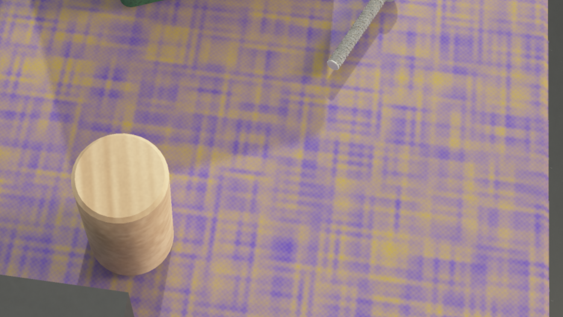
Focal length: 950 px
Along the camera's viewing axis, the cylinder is 21.1 cm out.
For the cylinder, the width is 2.1 cm.
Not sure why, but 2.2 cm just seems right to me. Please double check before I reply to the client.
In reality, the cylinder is 2.1 cm wide.
